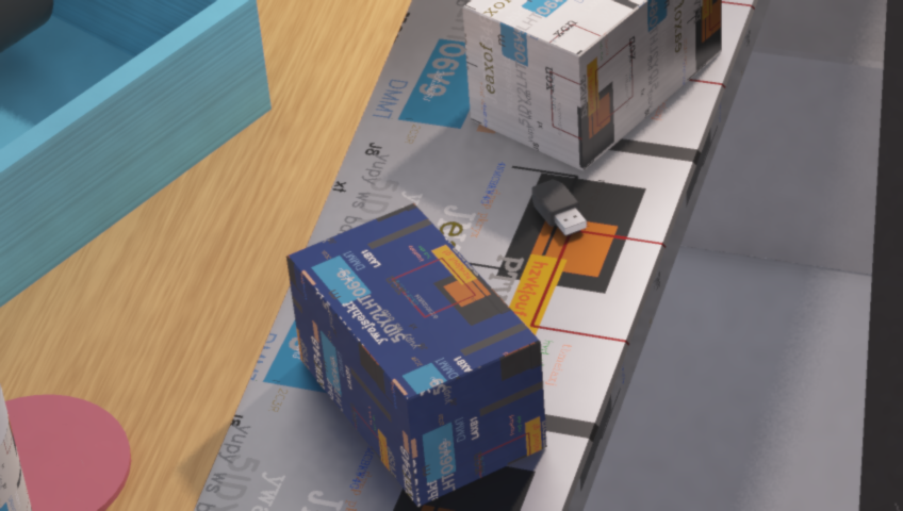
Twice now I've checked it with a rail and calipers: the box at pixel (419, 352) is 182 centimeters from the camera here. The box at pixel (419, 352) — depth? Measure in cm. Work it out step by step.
Depth ≈ 182.0 cm, as given
Answer: 182.0 cm
